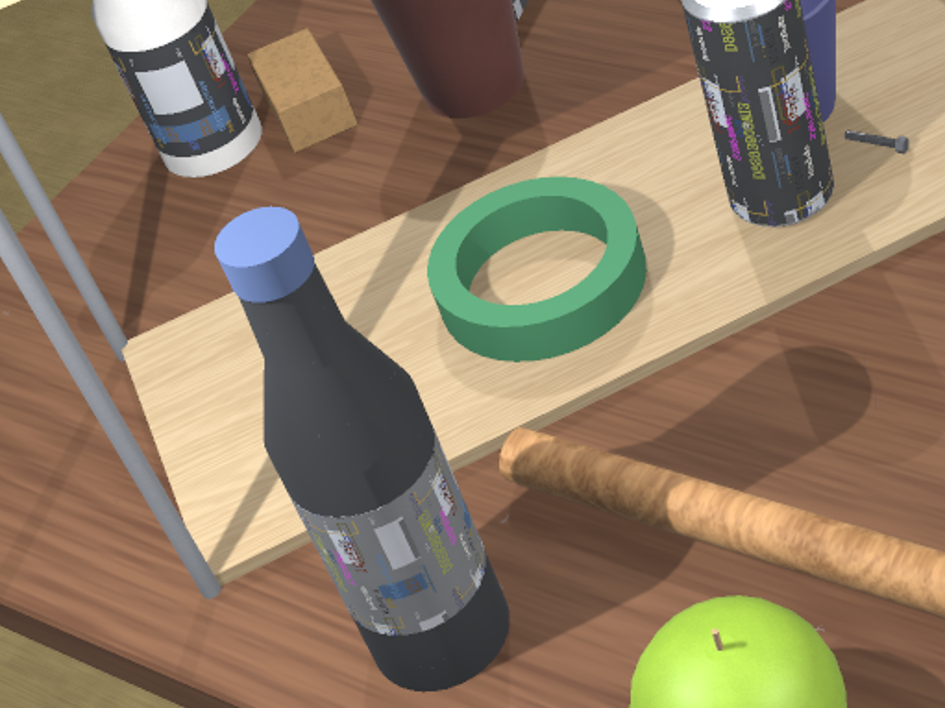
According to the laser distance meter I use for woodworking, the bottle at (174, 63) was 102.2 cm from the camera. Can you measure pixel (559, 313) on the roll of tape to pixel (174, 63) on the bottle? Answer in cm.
28.4

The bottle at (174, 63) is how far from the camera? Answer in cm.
102.2

